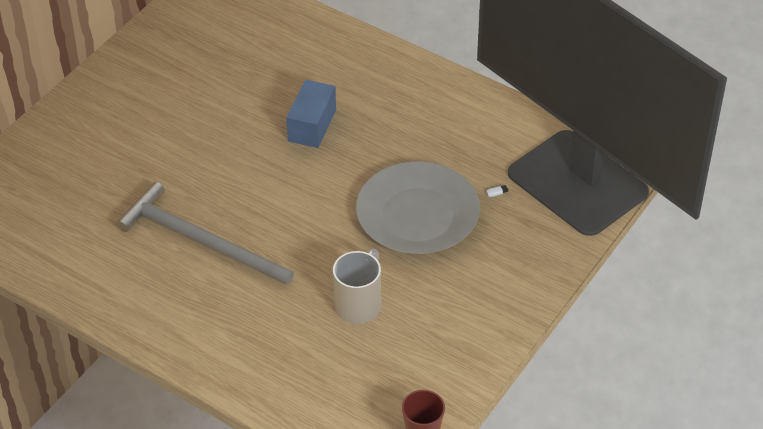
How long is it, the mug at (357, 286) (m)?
0.12 m
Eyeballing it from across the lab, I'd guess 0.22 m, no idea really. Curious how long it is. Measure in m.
0.12 m
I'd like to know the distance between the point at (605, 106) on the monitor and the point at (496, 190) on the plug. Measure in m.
0.28 m
